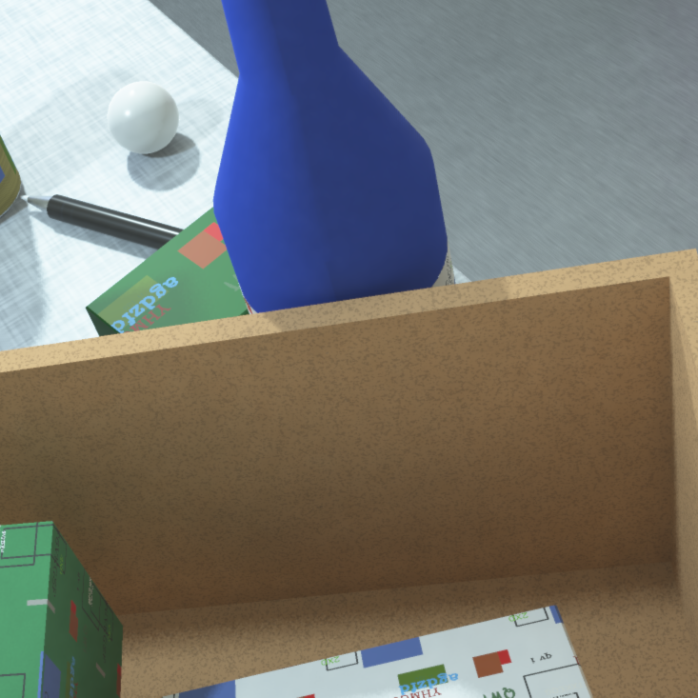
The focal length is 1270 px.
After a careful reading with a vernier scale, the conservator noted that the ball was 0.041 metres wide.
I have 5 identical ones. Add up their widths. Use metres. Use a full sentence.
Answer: It works out to 0.205 metres.
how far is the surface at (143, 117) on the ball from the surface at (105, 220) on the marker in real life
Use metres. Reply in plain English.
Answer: Straight-line distance, the surface at (105, 220) on the marker to the surface at (143, 117) on the ball: 0.067 metres.
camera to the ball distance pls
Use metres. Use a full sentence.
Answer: Along the camera's viewing axis, the ball is 0.734 metres out.
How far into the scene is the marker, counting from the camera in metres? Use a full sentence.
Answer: Seen from the camera, the marker lies at a depth of 0.713 metres.
